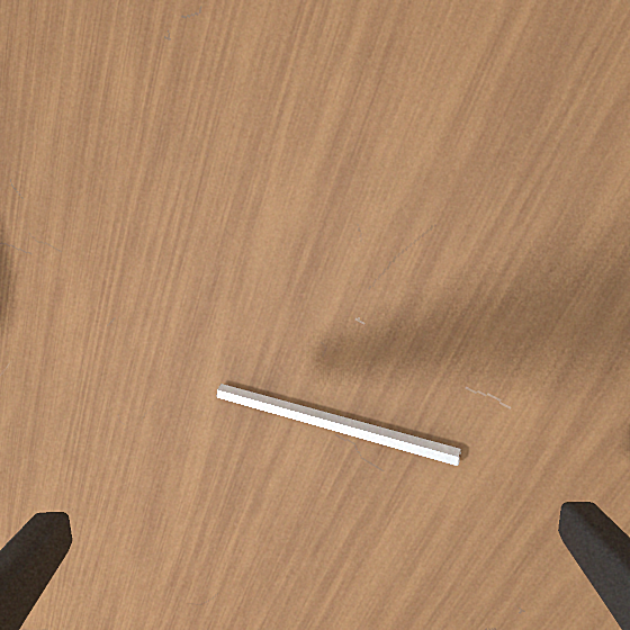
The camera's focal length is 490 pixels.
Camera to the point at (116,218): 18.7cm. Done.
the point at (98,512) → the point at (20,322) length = 9.7cm.
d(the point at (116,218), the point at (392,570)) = 16.6cm.
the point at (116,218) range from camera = 18.7cm.
